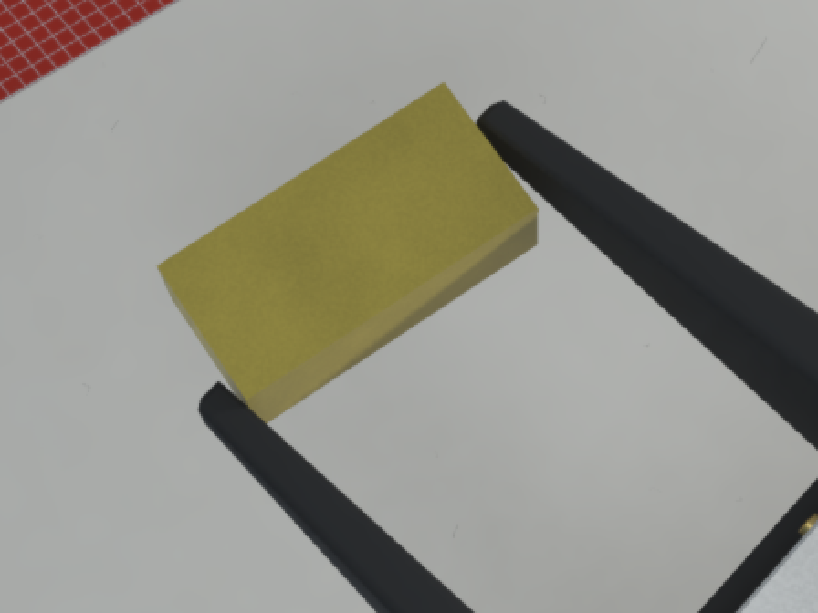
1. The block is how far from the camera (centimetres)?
Approximately 46.7 cm.
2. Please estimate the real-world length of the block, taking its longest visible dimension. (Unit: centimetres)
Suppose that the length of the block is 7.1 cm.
7.1 cm end to end.
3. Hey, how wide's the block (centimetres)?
3.9 cm
